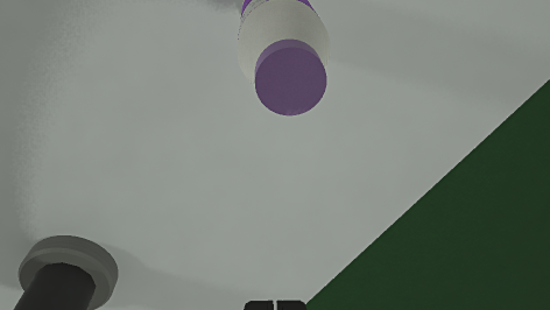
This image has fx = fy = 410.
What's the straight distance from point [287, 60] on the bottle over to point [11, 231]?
Between point [287, 60] on the bottle and point [11, 231], the distance is 36 centimetres.
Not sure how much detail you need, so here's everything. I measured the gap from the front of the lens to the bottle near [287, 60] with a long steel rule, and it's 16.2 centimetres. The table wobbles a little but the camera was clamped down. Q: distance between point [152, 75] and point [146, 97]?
The distance from point [152, 75] to point [146, 97] is 2 centimetres.
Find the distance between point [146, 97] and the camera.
The camera depth at point [146, 97] is 32.5 centimetres.
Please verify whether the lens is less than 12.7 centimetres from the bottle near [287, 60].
no
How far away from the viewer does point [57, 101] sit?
In camera coordinates, point [57, 101] has a depth of 32.4 centimetres.
